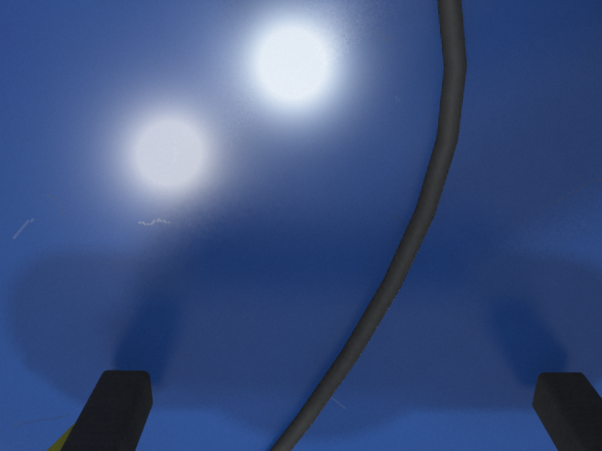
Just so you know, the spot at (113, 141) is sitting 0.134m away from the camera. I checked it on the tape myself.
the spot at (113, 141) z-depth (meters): 0.134
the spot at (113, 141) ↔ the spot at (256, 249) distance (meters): 0.044
